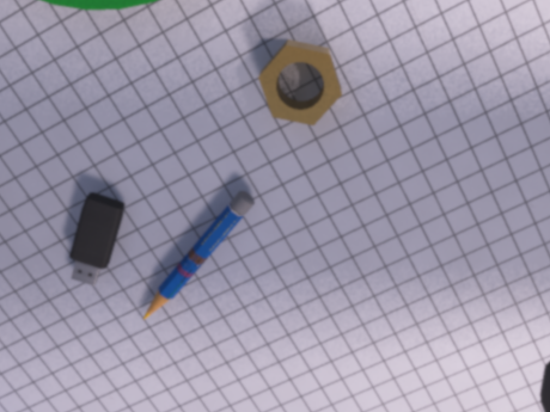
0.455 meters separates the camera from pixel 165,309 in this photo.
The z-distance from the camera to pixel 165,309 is 0.455 meters.
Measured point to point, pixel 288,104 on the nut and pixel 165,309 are 0.161 meters apart.
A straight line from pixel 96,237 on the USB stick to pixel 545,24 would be 0.283 meters long.
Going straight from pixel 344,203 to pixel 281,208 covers 0.038 meters.
